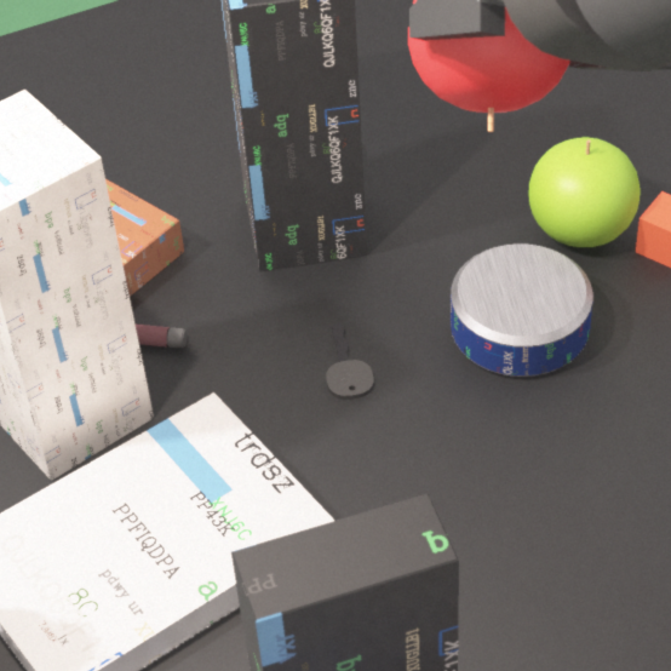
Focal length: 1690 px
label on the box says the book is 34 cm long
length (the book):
34 cm
